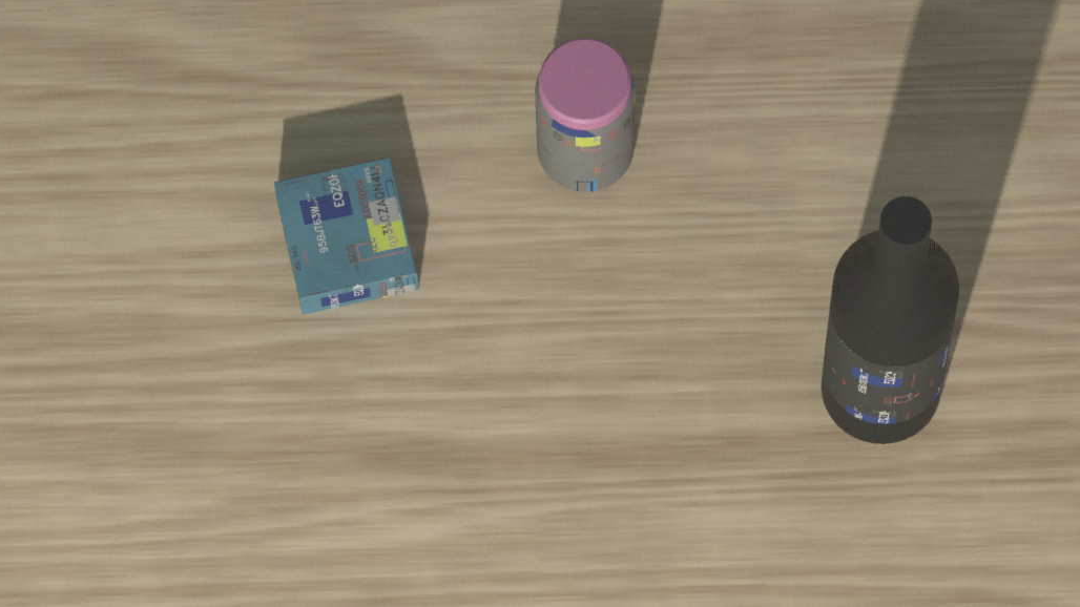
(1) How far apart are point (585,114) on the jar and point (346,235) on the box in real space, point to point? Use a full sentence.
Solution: The direct distance between point (585,114) on the jar and point (346,235) on the box works out to 0.18 metres.
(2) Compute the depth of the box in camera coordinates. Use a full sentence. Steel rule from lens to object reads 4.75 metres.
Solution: The range from the camera to the box is 4.75 metres.
